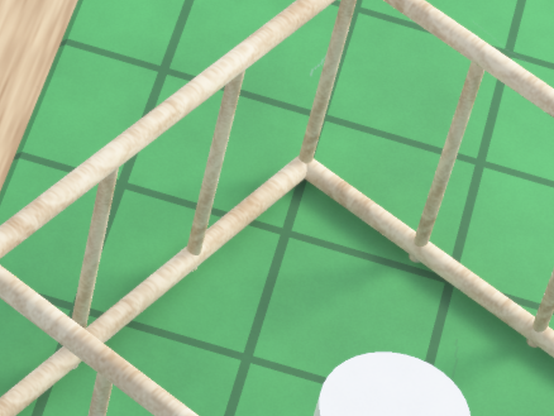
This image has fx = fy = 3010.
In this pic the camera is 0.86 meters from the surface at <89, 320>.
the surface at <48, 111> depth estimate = 0.911 meters
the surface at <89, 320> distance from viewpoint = 0.86 meters
